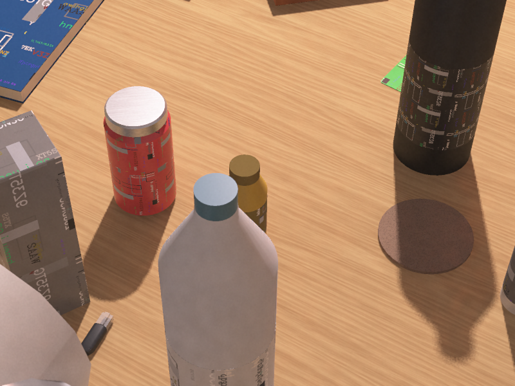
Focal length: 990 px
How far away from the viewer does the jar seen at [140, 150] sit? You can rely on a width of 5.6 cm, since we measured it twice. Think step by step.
Real size ≈ 5.6 cm, as given
Edges: (108, 155), (173, 146)
Size in the image = √((173 − 108)² + (155 − 146)²) = 66 px
Depth = focal length × real size ÷ size in the image = 990 × 5.6 ÷ 66 = 84.0 cm
